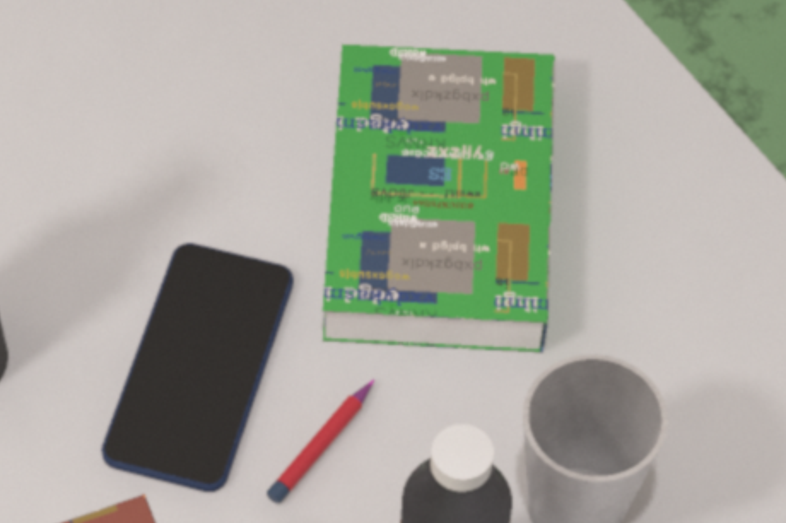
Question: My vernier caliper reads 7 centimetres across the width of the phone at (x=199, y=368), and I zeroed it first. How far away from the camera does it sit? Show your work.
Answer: True size ≈ 7.0 cm, as given
Edges: (139, 346), (258, 387)
Size in pixels = sqrt((258 - 139)^2 + (387 - 346)^2) = 126 px
Focal length ≈ 2350 px
Distance from the camera = focal length * true size / size in pixels = 2350 * 7.0 / 126 = 130.6 cm
